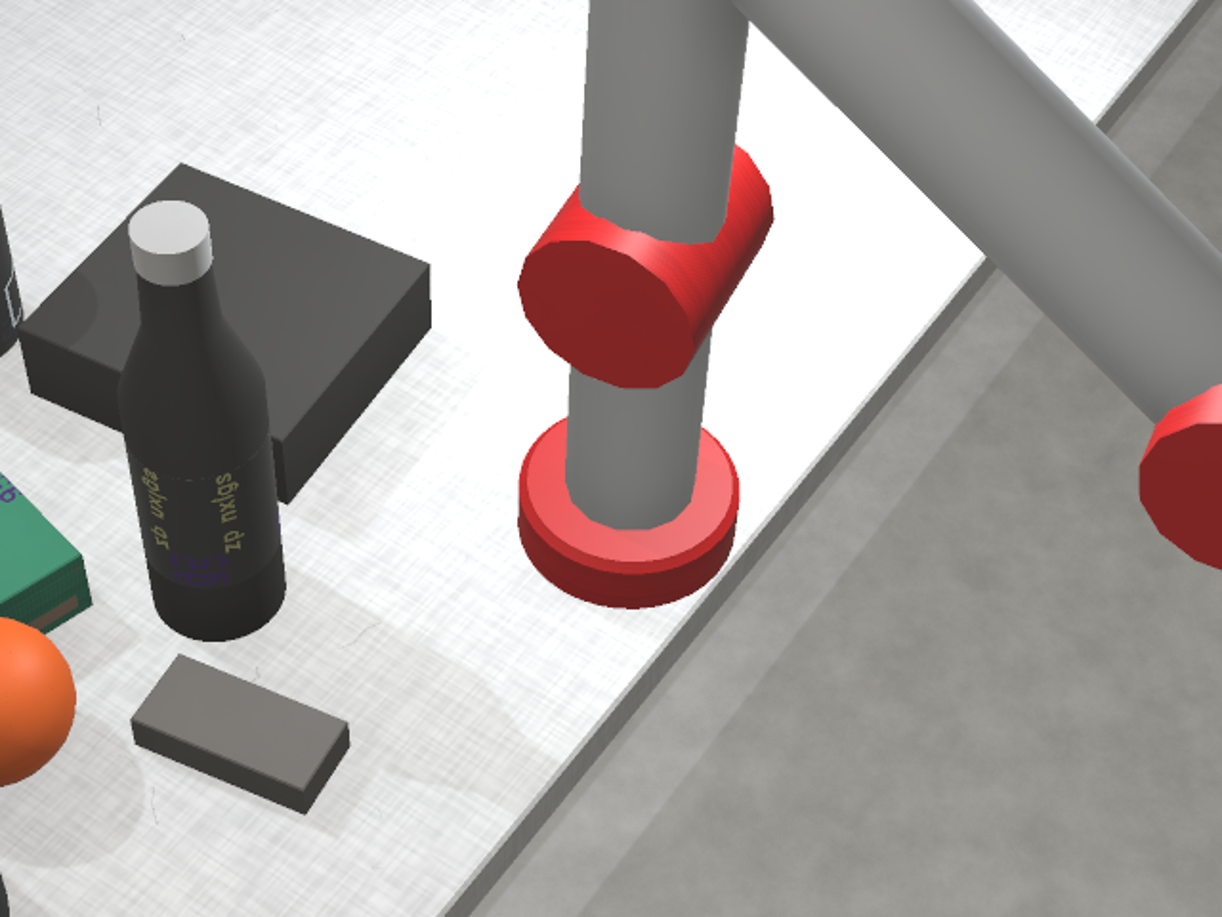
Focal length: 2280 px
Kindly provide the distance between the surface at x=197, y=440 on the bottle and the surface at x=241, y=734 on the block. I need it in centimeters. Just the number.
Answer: 14
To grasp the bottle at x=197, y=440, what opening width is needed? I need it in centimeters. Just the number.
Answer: 6
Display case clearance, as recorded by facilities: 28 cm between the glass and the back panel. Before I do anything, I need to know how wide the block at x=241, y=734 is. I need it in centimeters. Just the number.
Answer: 4
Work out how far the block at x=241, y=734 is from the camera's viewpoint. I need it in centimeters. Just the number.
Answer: 98
